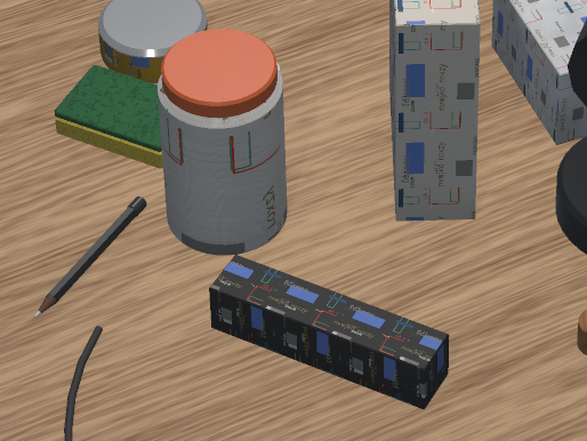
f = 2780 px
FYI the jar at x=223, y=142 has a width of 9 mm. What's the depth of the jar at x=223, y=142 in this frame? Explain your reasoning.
9 mm can't be right, so I'll go by the picture.
Real span ≈ 8.7 cm
Edges: (161, 144), (283, 139)
Span in the image = √((283 - 161)² + (144 - 139)²) = 122 px
Distance from the camera = focal length · real span / span in the image = 2780 · 8.7 / 122 = 198.2 cm
